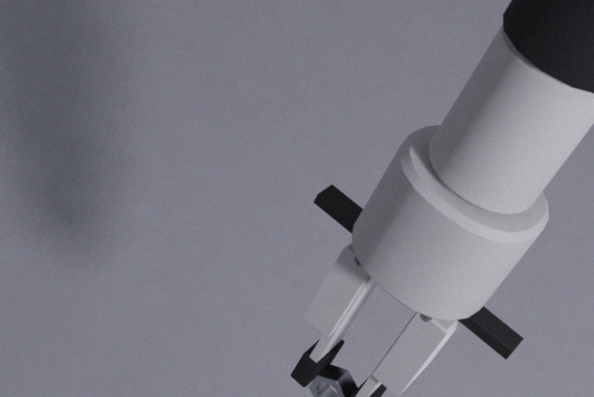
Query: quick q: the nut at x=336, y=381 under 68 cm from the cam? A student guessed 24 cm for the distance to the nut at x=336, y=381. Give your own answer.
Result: yes
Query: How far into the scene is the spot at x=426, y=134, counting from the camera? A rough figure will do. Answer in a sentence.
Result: The spot at x=426, y=134 sits 37 cm from the camera.
